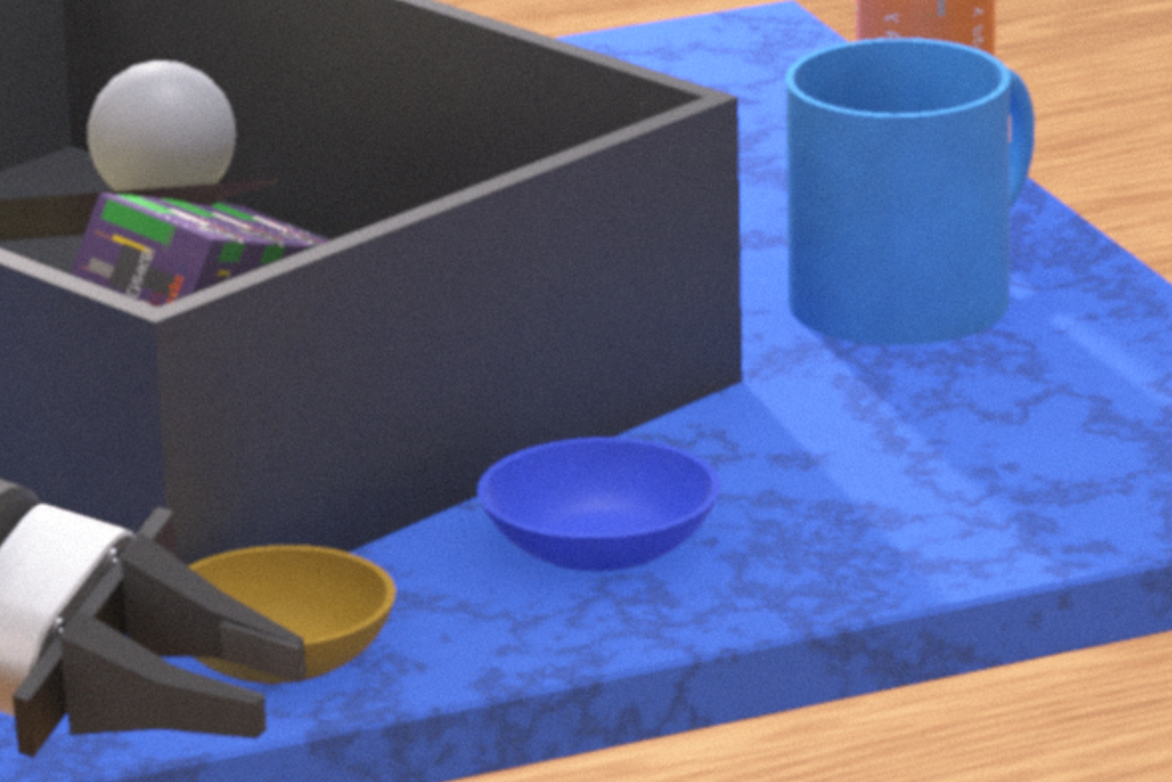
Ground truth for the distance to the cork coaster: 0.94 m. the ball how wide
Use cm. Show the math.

Depth ≈ 228.3 cm
Edges: (88, 130), (232, 119)
Apparent size = √((232 - 88)² + (130 - 119)²) = 144 px
Focal length ≈ 5910 px
Physical size = depth · apparent size / focal length = 228.3 · 144 / 5910 = 5.6 cm
